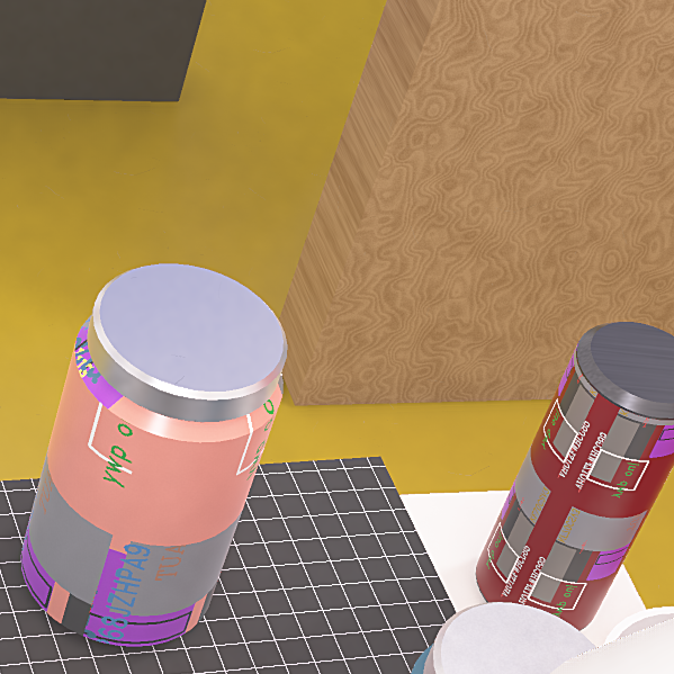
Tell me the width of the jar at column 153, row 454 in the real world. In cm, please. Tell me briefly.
Somewhere near 7.5 centimetres.
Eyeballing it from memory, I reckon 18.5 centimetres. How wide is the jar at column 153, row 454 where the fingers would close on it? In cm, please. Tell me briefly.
About 7.5 centimetres.
